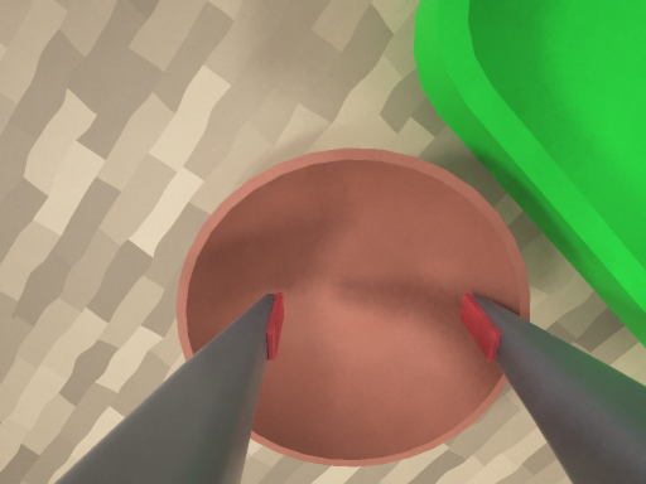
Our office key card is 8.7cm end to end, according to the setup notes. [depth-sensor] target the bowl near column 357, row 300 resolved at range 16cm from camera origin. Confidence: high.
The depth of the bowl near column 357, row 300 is 16cm.
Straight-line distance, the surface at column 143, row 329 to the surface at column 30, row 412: 8.6cm.
